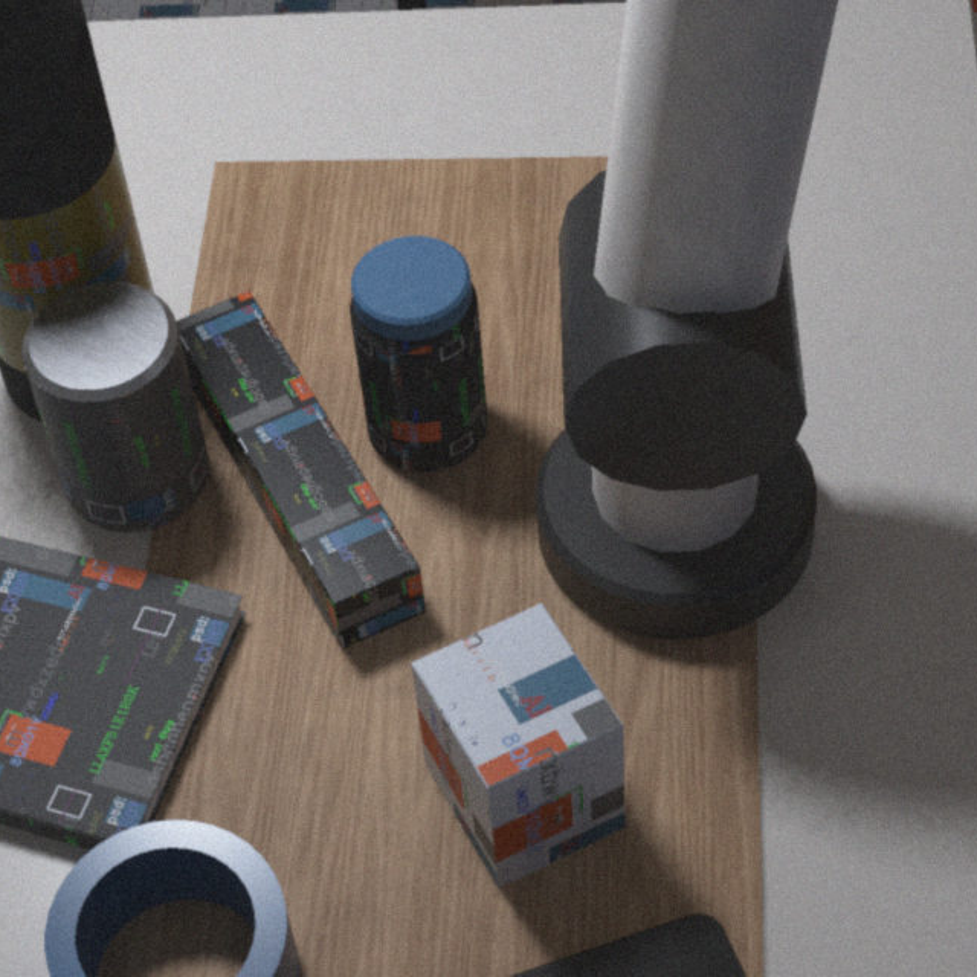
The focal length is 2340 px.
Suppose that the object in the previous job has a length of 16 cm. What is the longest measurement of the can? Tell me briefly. 12.5 cm end to end.
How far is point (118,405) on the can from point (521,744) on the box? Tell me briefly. That's roughly 25.4 cm.
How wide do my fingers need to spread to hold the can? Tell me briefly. 7.1 cm or so.
